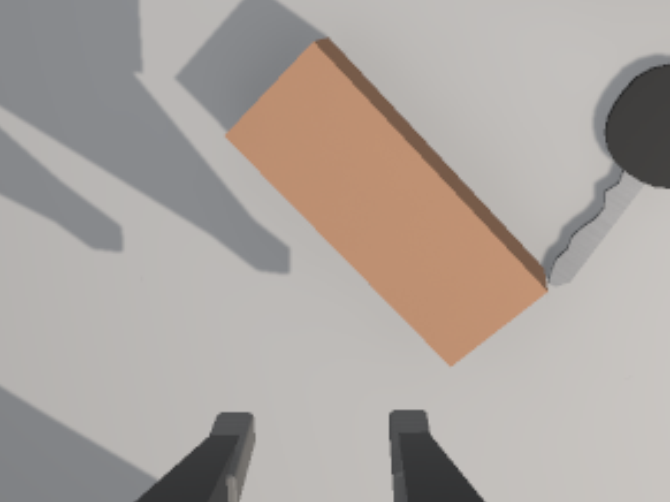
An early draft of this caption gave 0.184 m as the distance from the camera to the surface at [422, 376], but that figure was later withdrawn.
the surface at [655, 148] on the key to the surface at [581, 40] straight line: 0.03 m
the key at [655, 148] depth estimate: 0.171 m
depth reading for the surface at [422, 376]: 0.204 m
